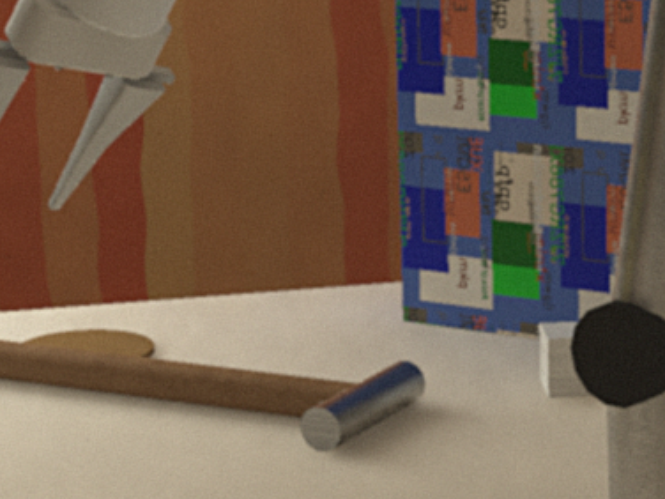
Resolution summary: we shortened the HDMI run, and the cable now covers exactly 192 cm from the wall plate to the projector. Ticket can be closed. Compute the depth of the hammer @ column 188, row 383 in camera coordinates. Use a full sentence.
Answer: Measured from the camera, the hammer @ column 188, row 383 is 185 cm away.
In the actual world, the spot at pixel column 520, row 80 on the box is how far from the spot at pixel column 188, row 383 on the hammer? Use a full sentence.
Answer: The direct distance between the spot at pixel column 520, row 80 on the box and the spot at pixel column 188, row 383 on the hammer works out to 30 cm.
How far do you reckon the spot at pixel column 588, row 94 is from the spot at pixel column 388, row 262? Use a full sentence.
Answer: Taking depth into account, the spot at pixel column 588, row 94 and the spot at pixel column 388, row 262 are 56 cm apart.
